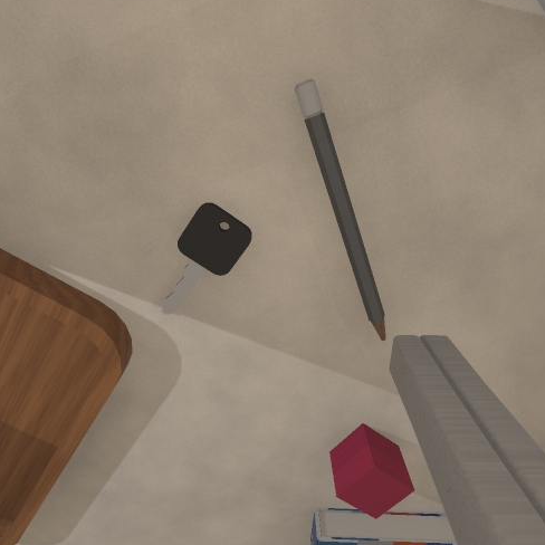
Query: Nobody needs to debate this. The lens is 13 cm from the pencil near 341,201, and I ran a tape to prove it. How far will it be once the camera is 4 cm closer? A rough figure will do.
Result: Going by the figure you gave, it's 9 cm.
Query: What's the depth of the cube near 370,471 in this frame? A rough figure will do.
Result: 16 cm from the camera.
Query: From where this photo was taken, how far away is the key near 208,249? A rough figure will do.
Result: It's 14 cm away.
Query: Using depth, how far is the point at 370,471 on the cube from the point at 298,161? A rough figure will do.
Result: 13 cm
